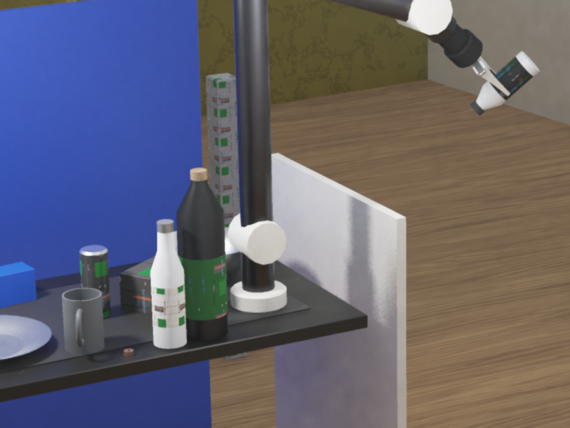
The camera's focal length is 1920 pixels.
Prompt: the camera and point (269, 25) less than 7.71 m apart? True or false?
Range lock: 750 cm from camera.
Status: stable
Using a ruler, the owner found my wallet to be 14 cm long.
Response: true

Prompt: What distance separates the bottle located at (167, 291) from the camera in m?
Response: 3.27 m

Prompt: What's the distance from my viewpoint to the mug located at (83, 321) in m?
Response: 3.27 m

